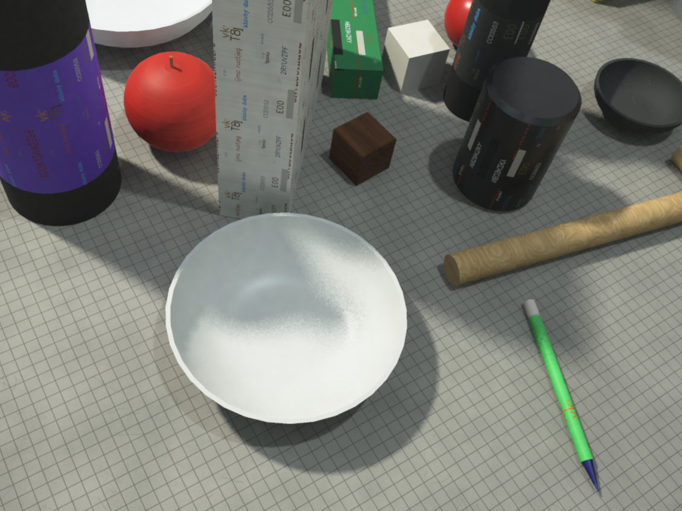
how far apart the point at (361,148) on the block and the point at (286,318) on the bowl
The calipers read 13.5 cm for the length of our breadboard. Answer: 15.5 cm.
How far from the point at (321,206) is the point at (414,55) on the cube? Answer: 17.1 cm.
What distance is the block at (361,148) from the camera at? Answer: 58.1 cm.
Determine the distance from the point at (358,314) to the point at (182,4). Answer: 38.1 cm.
